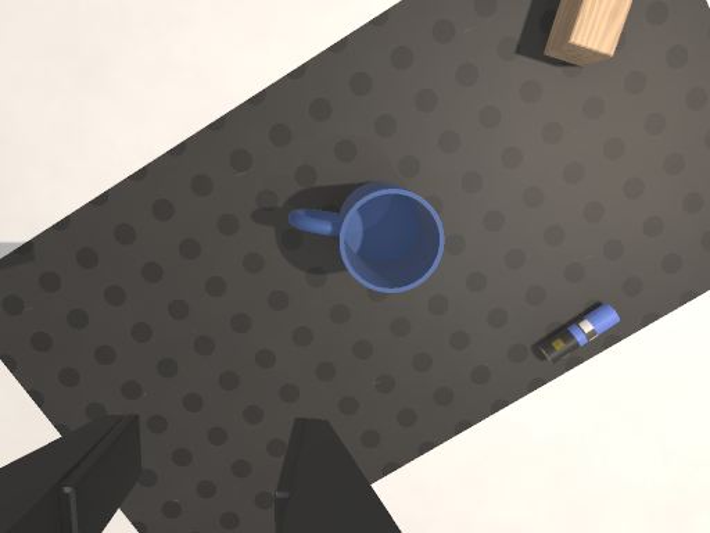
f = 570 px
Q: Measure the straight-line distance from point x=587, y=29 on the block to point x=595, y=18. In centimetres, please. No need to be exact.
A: 1 cm.
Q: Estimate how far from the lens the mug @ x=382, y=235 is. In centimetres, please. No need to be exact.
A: 46 cm.
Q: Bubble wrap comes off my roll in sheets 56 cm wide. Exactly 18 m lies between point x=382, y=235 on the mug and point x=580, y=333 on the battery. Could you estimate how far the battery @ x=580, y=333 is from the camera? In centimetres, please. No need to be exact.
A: 47 cm.
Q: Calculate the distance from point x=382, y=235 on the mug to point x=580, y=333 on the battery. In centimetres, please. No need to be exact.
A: 18 m can't be right. It looks like about 18 cm.
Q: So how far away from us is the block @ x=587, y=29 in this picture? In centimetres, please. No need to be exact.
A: 39 cm.
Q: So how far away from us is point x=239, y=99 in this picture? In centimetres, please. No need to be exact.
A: 44 cm.
